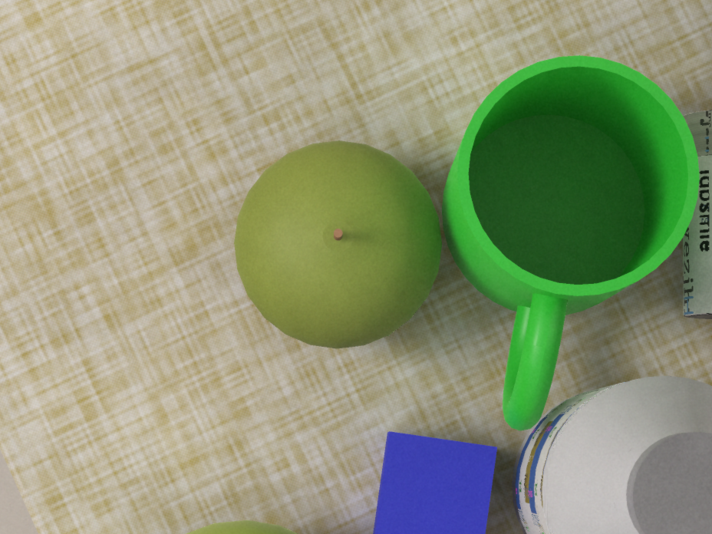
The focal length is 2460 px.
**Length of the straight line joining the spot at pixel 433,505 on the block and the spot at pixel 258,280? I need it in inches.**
~3.3 inches

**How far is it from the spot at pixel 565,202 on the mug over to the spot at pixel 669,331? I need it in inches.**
~2 inches

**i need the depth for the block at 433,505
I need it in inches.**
~28.4 inches

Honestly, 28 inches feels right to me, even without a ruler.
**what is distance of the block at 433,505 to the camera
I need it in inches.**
~28.4 inches

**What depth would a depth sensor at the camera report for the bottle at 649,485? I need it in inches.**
~22.4 inches

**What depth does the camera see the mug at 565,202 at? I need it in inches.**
~29.8 inches

